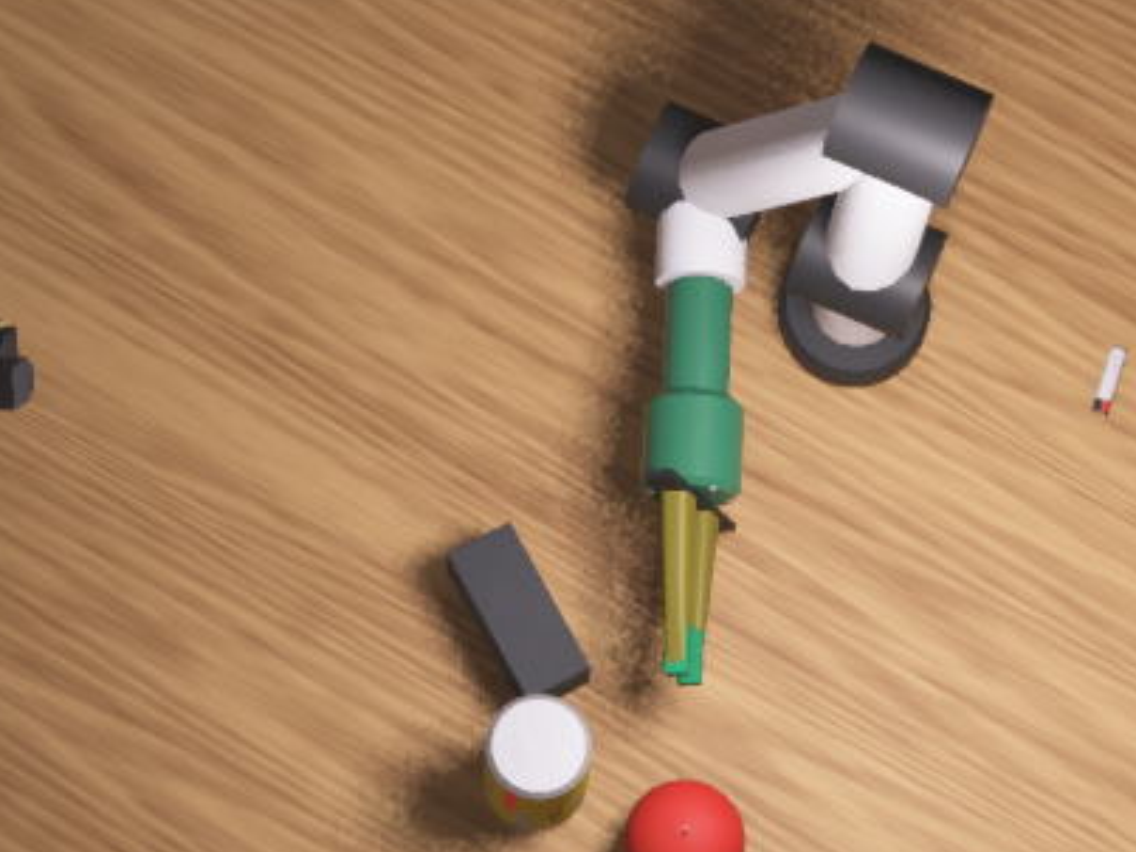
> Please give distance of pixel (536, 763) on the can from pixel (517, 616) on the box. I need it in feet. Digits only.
0.4
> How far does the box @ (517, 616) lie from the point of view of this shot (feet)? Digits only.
13.6
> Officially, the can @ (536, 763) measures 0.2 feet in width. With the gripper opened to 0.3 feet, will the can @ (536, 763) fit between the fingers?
yes
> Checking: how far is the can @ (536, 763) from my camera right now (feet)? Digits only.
13
